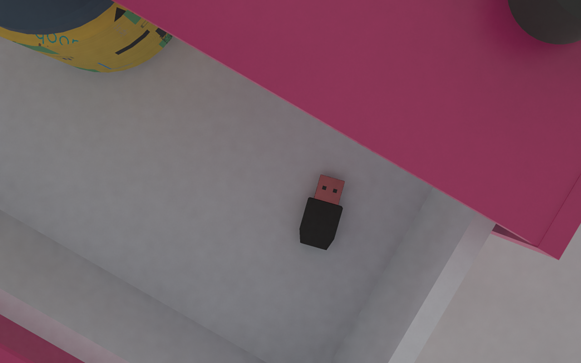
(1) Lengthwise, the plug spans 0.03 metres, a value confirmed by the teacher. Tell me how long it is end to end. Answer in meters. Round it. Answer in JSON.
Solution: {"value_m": 0.03}
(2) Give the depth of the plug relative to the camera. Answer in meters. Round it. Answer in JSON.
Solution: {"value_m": 0.34}
